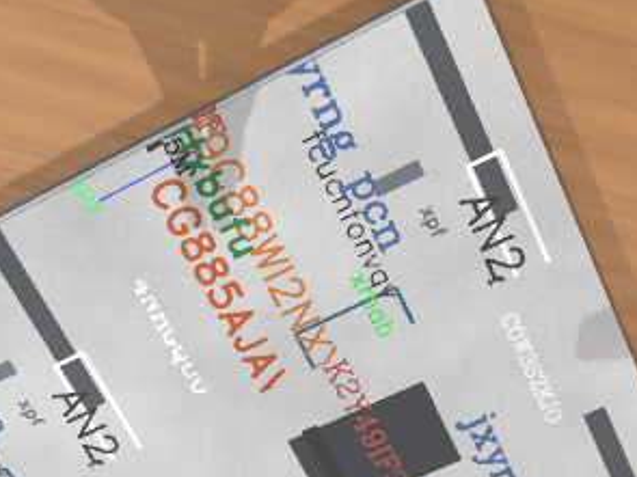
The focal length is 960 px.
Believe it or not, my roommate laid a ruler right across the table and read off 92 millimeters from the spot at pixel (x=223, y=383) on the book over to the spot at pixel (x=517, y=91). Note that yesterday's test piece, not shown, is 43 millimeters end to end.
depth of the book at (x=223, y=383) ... 225 millimeters
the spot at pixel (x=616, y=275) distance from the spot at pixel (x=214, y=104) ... 103 millimeters
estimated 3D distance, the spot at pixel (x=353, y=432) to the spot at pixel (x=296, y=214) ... 56 millimeters
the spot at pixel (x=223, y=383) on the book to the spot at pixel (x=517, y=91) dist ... 92 millimeters
